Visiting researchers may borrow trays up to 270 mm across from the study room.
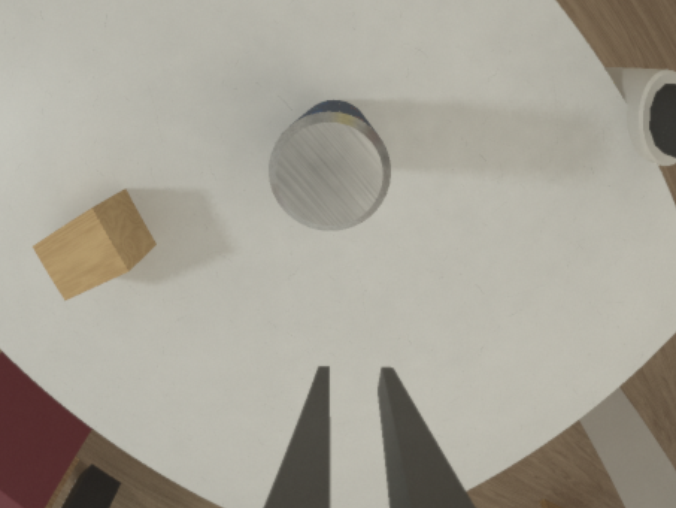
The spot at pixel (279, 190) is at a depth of 161 mm.
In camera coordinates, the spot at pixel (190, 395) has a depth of 400 mm.
